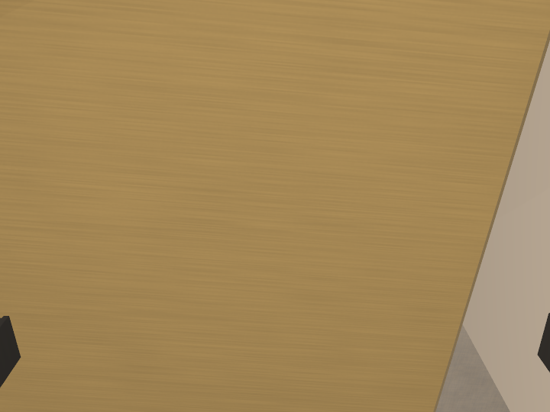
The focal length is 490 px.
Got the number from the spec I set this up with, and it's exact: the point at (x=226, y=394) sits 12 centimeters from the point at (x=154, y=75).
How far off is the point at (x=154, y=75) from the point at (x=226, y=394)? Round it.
12 centimeters.
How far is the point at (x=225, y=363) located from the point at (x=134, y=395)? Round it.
Approximately 4 centimeters.
